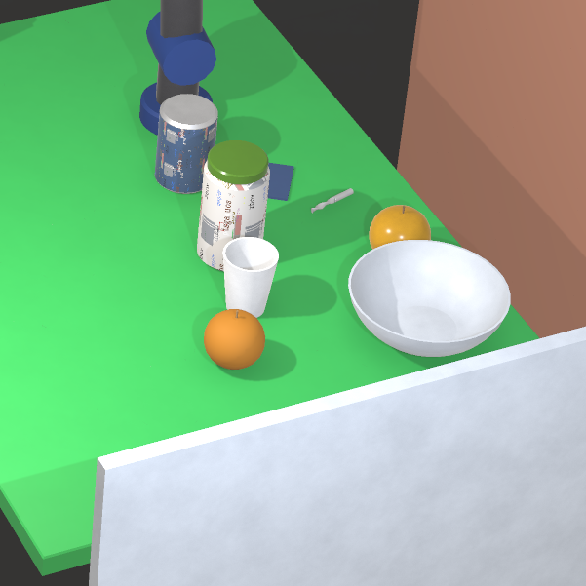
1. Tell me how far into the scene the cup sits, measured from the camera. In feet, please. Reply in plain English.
The camera is separated from the cup by 12.5 feet.
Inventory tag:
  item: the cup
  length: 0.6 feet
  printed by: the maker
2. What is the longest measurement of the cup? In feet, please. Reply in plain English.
The span of the cup along its longest direction is 0.6 feet.
